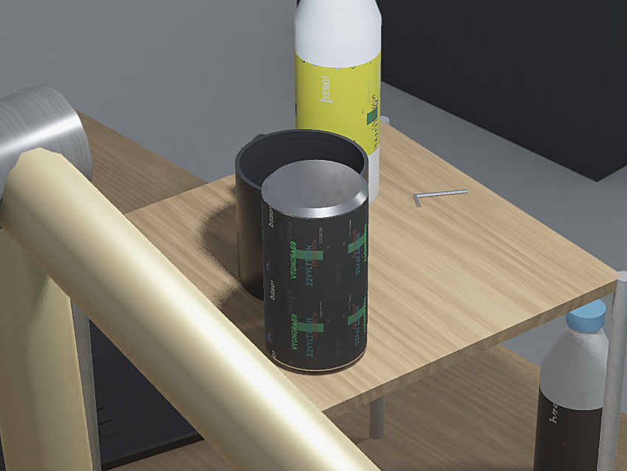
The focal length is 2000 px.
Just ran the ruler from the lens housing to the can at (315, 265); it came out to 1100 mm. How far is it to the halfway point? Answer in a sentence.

Going by the figure you gave, it's 550 mm.

